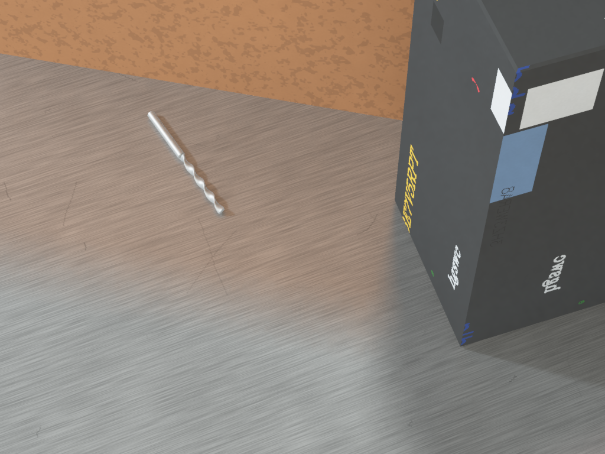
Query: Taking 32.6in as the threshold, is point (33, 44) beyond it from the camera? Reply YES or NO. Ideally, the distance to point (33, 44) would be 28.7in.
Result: NO
